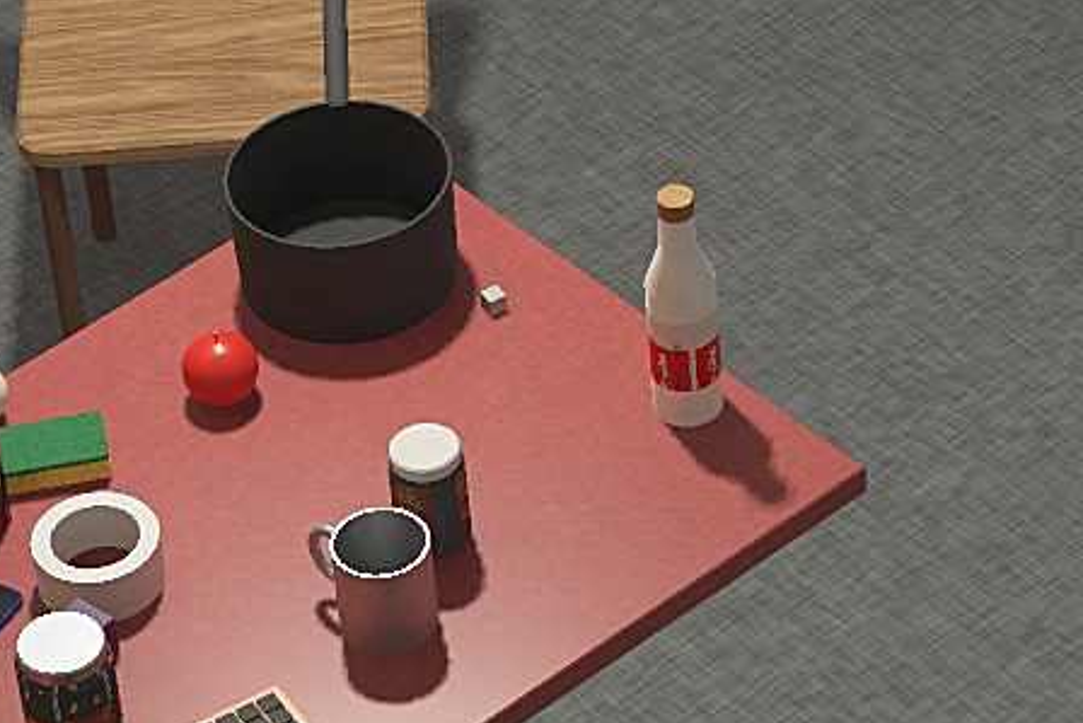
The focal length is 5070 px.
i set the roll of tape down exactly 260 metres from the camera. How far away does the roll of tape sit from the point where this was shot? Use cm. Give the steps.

260 metres can't be right, so I'll go by the picture.
Actual span: about 10.6 cm
Opposite edges: (35, 557), (163, 557)
Apparent span = 163 - 35 = 128 px
Distance from the camera = focal length * actual span / apparent span = 5070 * 10.6 / 128 = 419.9 cm
